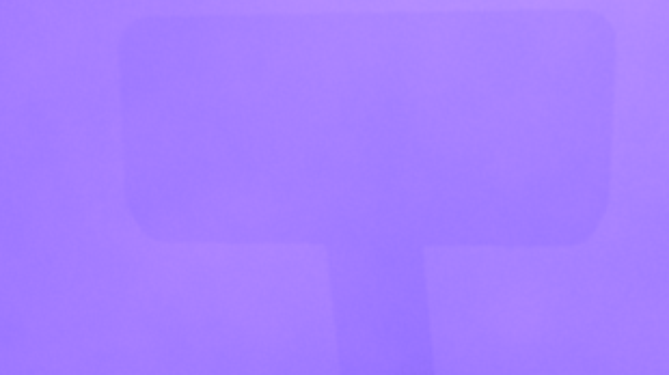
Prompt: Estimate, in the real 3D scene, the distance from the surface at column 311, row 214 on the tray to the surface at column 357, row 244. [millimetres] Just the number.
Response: 11

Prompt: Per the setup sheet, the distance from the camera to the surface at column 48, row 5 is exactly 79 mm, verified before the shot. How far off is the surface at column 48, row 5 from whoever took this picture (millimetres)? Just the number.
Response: 79

